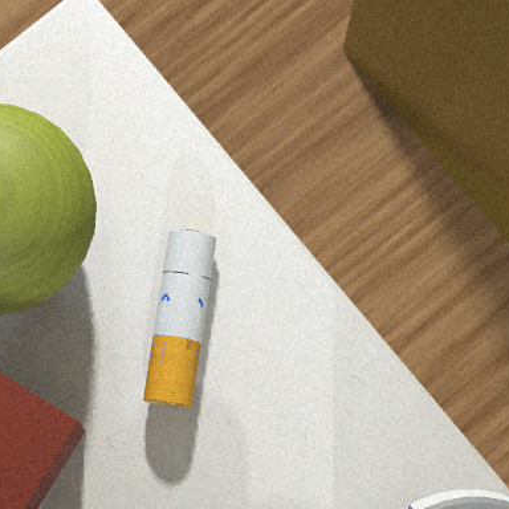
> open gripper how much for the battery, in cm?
1.7
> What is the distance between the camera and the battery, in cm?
83.2
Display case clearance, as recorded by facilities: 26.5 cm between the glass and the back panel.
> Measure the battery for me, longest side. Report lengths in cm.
6.7
